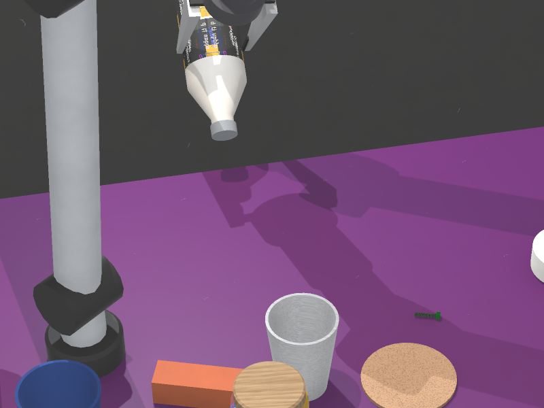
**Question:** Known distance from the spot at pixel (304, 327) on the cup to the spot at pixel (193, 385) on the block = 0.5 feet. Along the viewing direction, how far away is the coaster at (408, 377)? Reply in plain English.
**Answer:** It's 6.4 feet away.

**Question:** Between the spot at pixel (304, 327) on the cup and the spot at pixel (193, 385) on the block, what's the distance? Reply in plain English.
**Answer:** The answer is 0.5 feet.

